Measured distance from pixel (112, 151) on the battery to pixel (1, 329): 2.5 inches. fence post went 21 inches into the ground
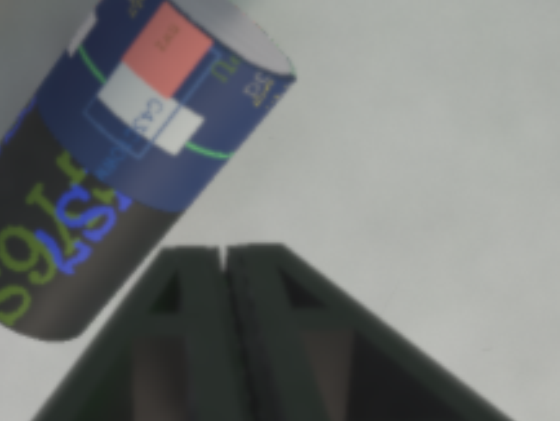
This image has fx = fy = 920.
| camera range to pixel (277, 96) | 5.1 inches. |
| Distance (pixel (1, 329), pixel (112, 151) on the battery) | 2.5 inches. |
